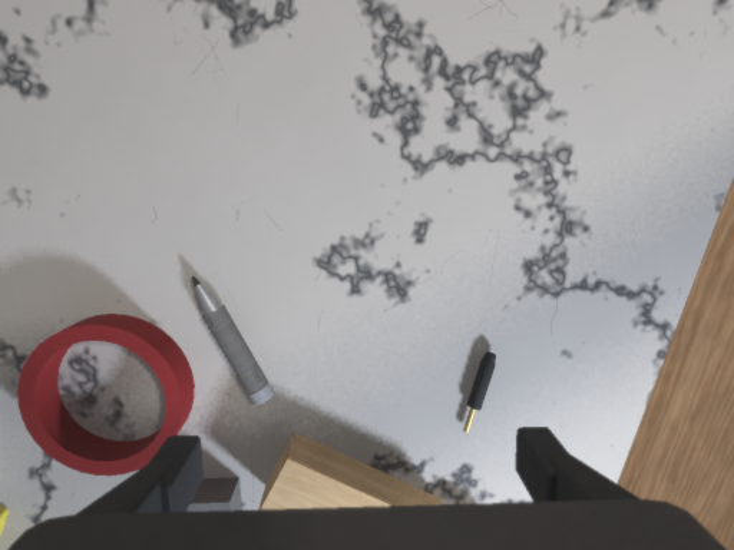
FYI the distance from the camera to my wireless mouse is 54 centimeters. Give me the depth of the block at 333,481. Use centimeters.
30 centimeters.

